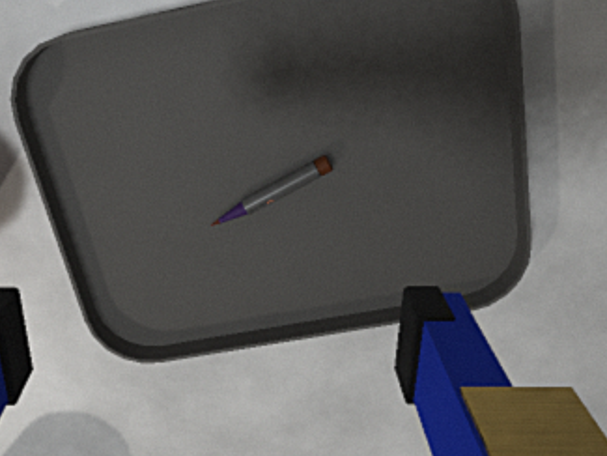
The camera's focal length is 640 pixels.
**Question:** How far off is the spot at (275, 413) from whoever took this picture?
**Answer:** roughly 19.9 in

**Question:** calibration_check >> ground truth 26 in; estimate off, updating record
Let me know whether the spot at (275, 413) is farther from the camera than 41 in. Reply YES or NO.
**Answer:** NO

